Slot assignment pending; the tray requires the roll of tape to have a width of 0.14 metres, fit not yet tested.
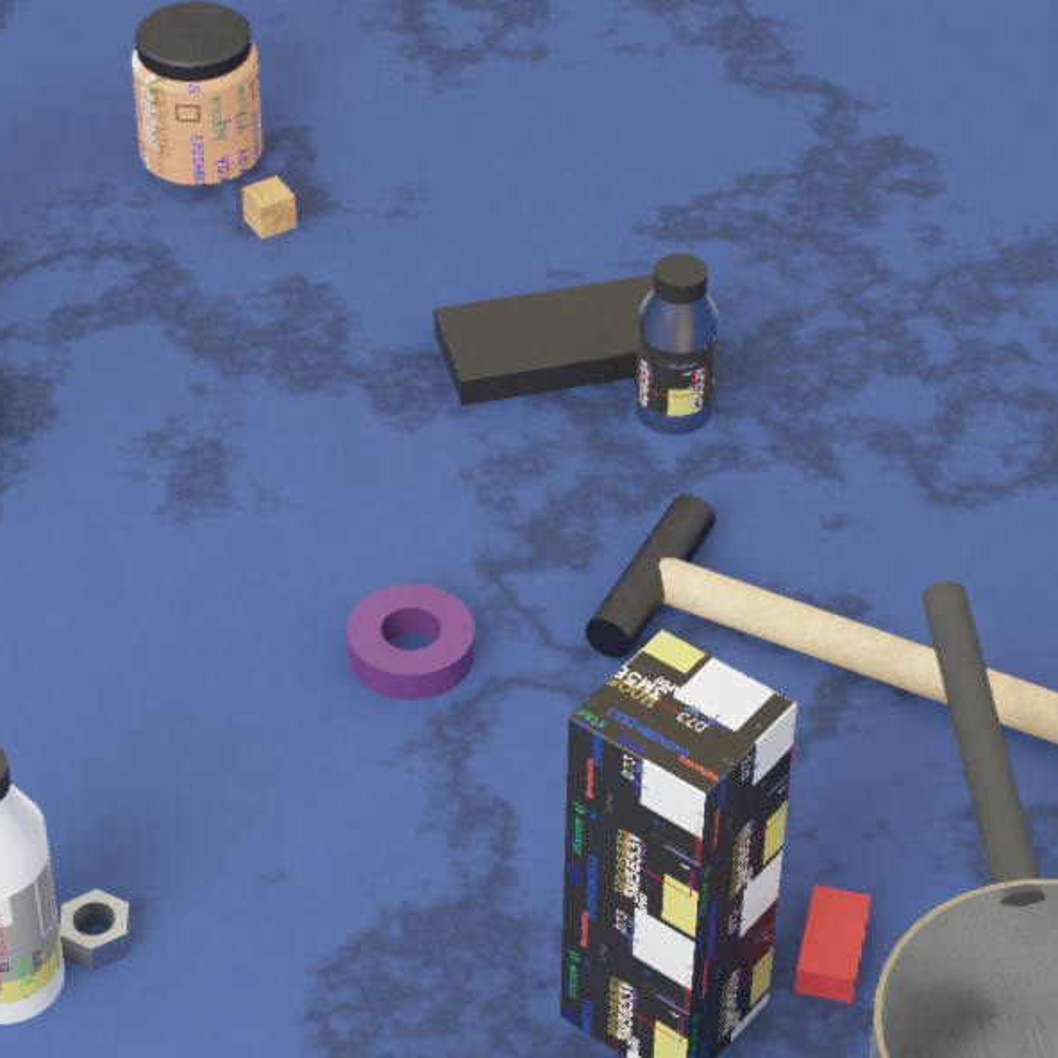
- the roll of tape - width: 0.07 metres
